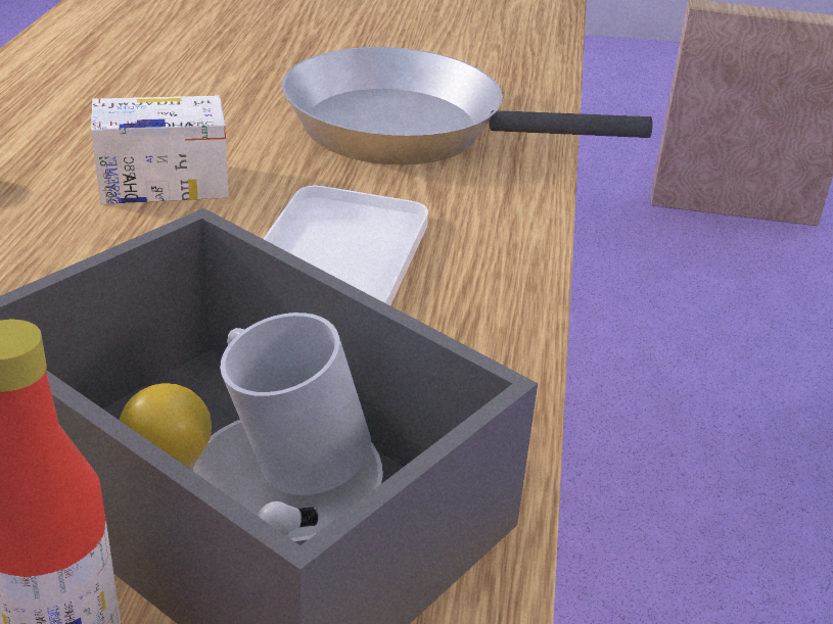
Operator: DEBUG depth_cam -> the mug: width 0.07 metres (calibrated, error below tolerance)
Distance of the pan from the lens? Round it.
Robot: about 1.24 metres
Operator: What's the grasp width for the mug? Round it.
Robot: 0.07 metres
